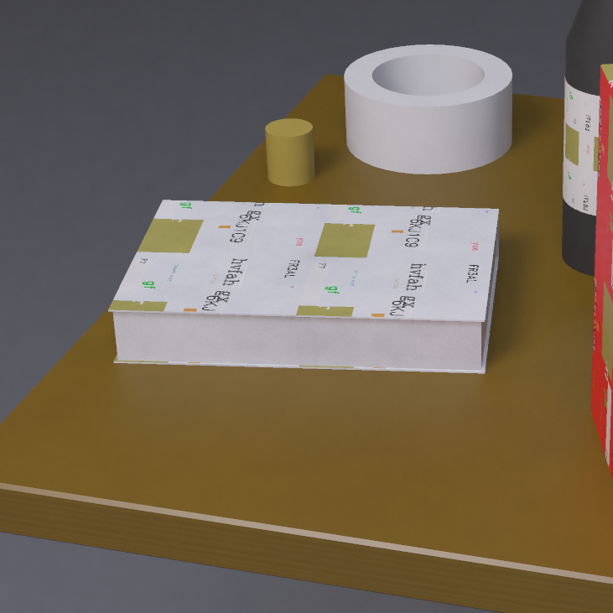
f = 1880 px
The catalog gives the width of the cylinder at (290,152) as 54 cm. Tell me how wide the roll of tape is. I'd put it at 11.1 cm.
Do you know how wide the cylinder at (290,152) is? It looks closer to 3 cm, so I'd double-check that 54 cm.
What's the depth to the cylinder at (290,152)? 121 cm.
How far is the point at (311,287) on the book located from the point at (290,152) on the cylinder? 20.4 cm or so.
